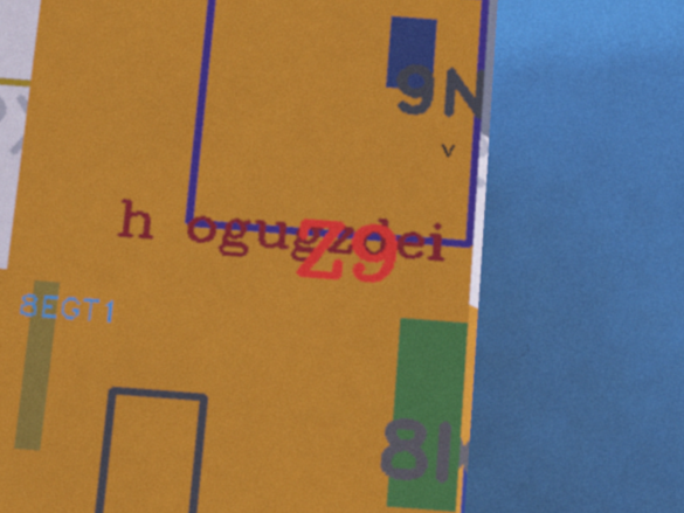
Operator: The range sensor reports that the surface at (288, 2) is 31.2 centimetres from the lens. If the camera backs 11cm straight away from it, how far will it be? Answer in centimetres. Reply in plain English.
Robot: That would be 42.2cm.
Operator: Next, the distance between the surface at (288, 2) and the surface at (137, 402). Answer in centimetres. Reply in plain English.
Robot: Going straight from the surface at (288, 2) to the surface at (137, 402) covers 4.2cm.
